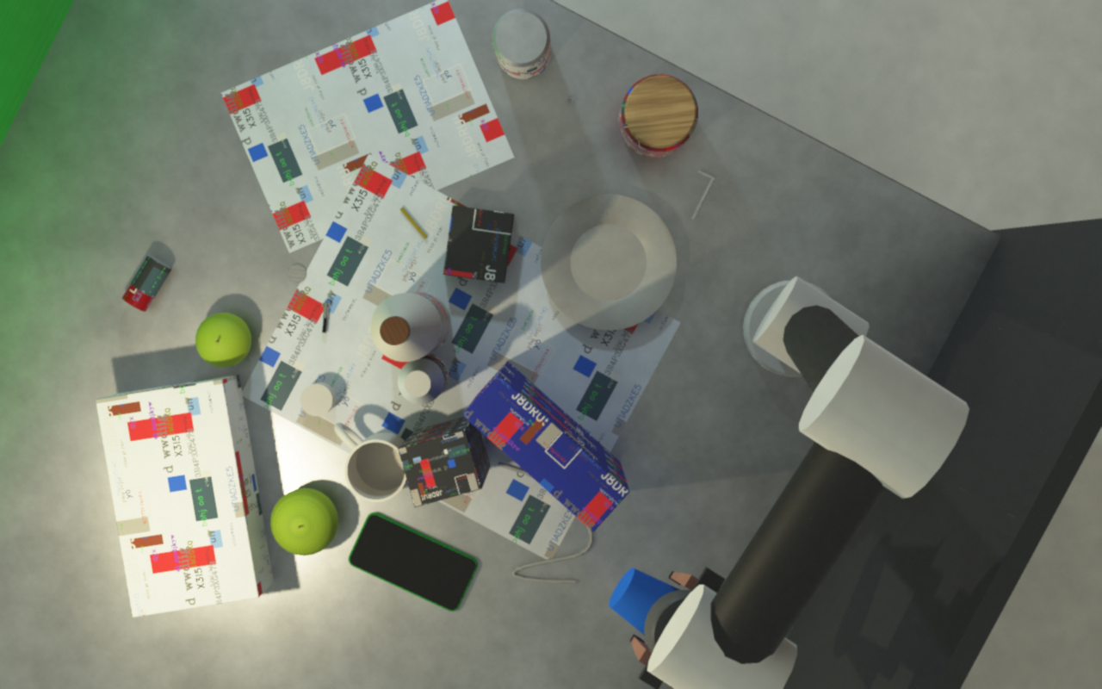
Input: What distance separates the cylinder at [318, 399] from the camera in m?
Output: 1.96
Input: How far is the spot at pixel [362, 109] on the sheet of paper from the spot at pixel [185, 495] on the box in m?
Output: 0.51
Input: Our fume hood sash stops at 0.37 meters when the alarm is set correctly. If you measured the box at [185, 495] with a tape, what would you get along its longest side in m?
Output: 0.26
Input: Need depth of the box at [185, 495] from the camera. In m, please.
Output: 1.9
